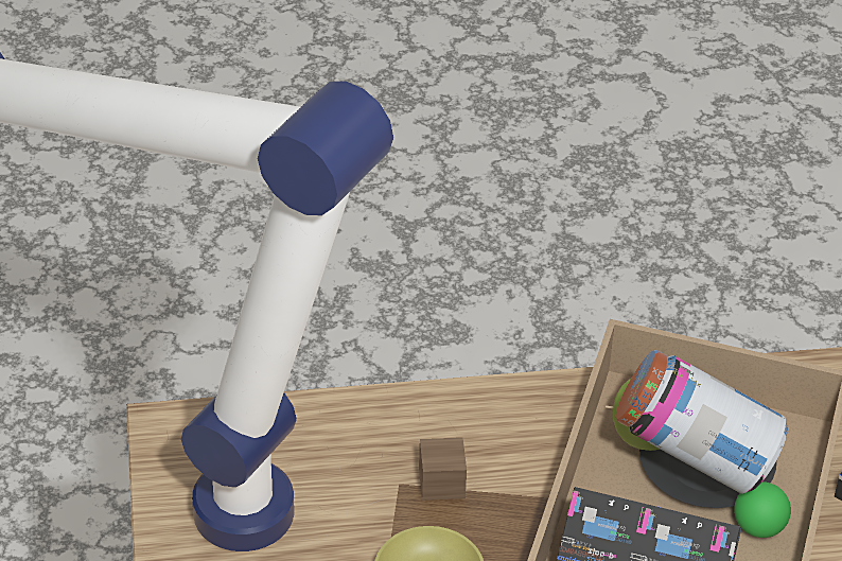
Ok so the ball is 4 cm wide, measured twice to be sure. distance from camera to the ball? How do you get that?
Actual size ≈ 4.0 cm, as given
Endpoints: (738, 523), (788, 498)
Size in the image = √((788 - 738)² + (523 - 498)²) = 56 px
Focal length ≈ 2130 px
Depth = focal length × actual size / size in the image = 2130 × 4.0 / 56 = 152.1 cm
